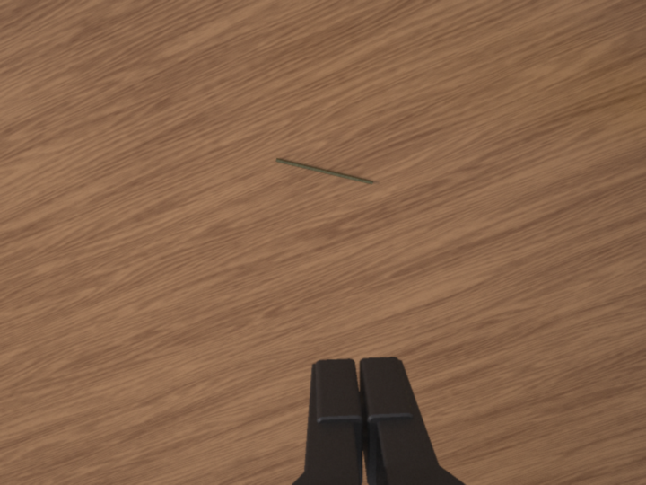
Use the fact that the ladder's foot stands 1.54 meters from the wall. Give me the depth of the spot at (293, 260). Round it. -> around 0.4 meters
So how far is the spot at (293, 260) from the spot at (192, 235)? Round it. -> around 0.08 meters
